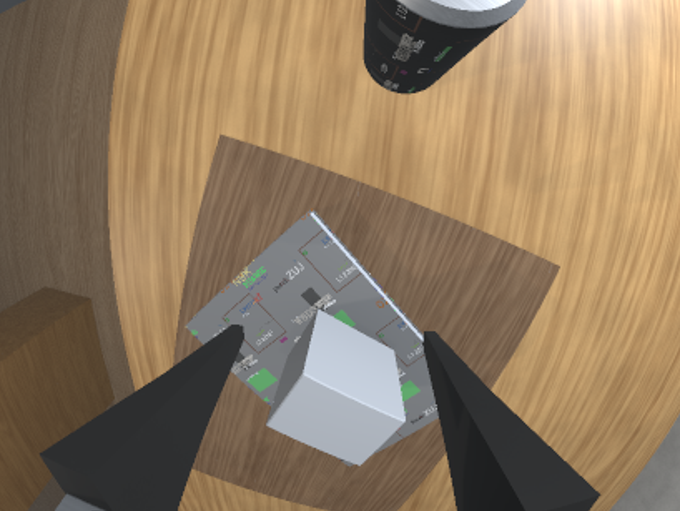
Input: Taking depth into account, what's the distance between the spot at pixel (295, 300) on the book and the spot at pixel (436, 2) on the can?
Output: approx. 19.1 centimetres
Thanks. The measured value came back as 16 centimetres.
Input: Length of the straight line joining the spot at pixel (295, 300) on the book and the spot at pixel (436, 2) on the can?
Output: 16 centimetres
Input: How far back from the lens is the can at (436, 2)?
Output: approx. 6.4 centimetres
